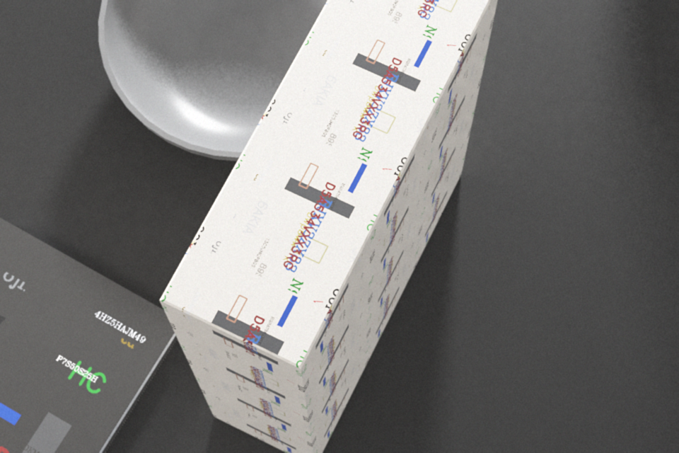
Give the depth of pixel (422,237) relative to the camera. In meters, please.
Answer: The depth is 0.678 m.
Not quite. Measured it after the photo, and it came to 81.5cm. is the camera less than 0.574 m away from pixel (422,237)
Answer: No
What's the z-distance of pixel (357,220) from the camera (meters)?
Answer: Depth: 0.597 m.
